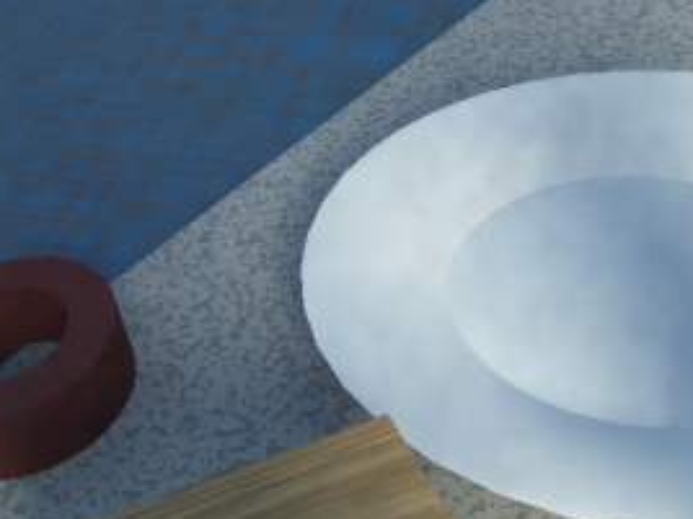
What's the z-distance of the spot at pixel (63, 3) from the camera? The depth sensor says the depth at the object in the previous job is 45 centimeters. 40.1 centimeters
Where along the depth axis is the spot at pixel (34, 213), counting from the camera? 28.1 centimeters
